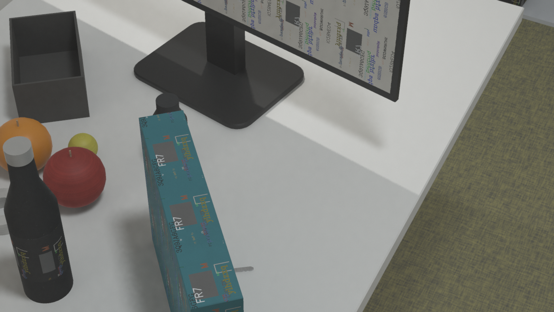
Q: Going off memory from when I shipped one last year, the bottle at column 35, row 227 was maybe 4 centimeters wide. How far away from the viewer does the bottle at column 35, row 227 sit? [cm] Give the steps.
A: Real span ≈ 5.9 cm
Endpoints: (7, 225), (59, 214)
Apparent span = √((59 - 7)² + (225 - 214)²) = 53 px
Focal length ≈ 1020 px
Depth = focal length × real span / apparent span = 1020 × 5.9 / 53 = 113.5 cm
